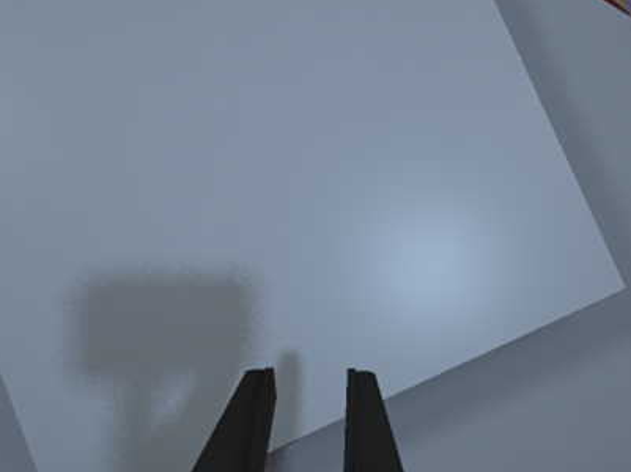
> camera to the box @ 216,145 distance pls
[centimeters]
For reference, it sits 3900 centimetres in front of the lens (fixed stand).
About 21.4 centimetres, going by the photo. Is 3900 centimetres a typo?
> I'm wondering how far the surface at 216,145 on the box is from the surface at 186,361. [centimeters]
That's roughly 8.2 centimetres.
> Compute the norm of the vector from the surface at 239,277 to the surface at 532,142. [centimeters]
12.7 centimetres
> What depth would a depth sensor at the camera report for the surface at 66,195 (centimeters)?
The surface at 66,195 sits about 21.2 centimetres away.
